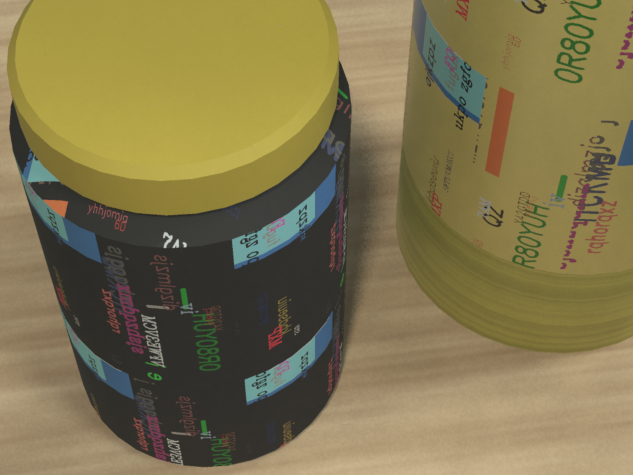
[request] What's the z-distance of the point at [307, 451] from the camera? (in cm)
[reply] Measured from the camera, the point at [307, 451] is 35.2 cm away.
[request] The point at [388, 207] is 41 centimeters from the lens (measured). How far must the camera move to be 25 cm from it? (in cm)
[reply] Going by the figure you gave, it's 16 cm.
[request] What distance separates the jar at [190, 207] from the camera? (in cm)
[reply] Relative to the camera, the jar at [190, 207] sits at a depth of 26.2 cm.
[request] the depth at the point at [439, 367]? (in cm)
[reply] The point at [439, 367] is at a depth of 37.8 cm.
